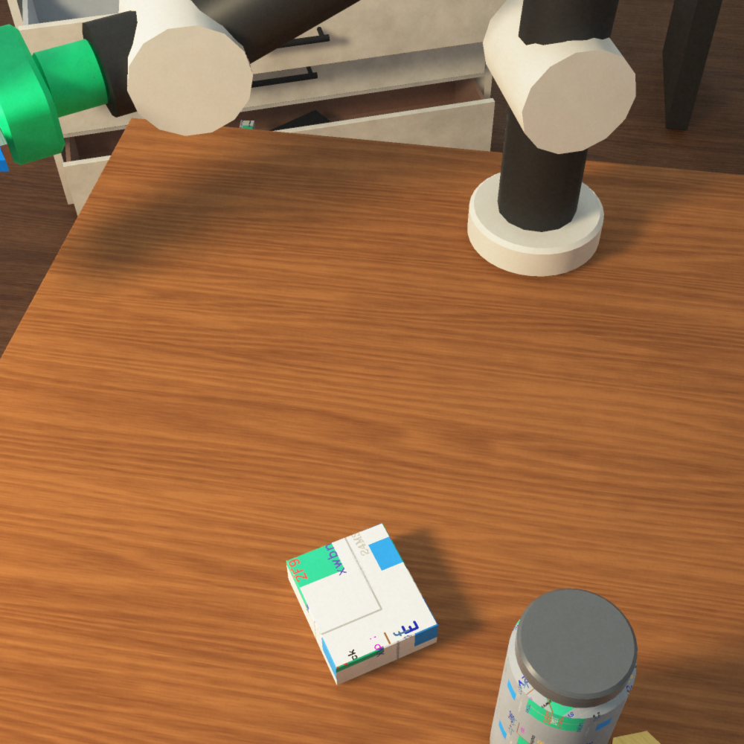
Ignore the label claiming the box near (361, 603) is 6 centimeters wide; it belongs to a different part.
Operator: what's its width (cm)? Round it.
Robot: 8
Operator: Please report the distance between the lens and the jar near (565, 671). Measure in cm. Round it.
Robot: 53
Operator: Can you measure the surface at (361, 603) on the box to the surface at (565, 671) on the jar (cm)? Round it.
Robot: 20
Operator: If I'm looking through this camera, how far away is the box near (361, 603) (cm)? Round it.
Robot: 69
